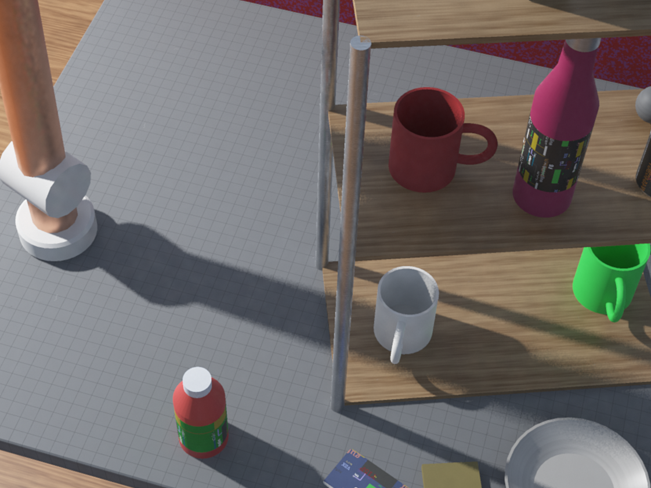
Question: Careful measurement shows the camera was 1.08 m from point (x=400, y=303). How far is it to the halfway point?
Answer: 0.54 m

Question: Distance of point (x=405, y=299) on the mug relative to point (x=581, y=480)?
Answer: approximately 0.21 m

